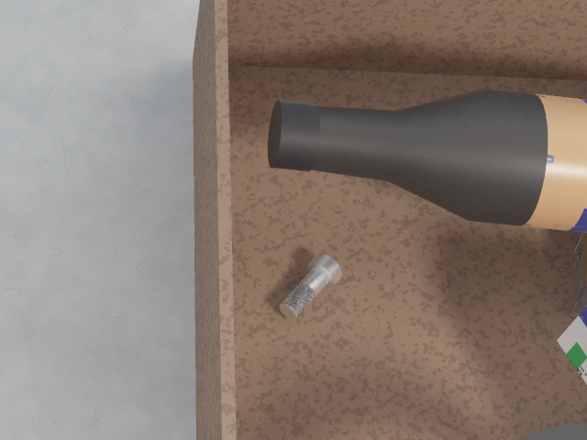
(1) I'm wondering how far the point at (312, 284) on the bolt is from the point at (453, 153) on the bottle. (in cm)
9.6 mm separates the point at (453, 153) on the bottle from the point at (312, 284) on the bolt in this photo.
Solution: It looks closer to 9.6 centimetres, so I'd double-check that 9.6 mm.
